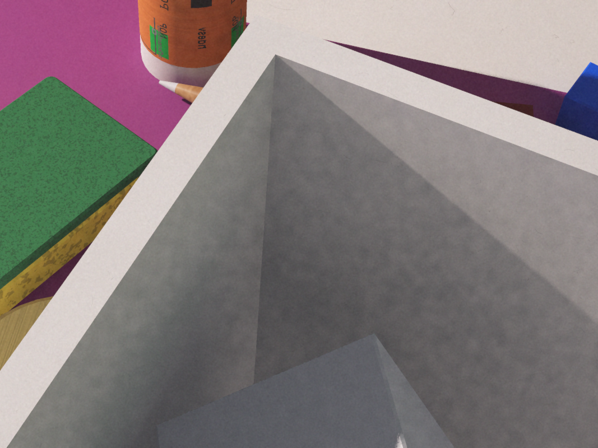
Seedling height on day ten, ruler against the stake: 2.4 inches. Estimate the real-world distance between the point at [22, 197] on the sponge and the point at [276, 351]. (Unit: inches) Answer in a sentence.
As the crow flies, the point at [22, 197] on the sponge to the point at [276, 351] is 6.3 inches.
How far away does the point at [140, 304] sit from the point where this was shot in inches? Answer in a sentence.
The range from the camera to the point at [140, 304] is 11.4 inches.
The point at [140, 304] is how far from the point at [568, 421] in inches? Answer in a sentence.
The Euclidean distance from the point at [568, 421] to the point at [140, 304] measures 6.2 inches.
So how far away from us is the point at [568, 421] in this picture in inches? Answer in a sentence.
The z-distance from the camera to the point at [568, 421] is 15 inches.
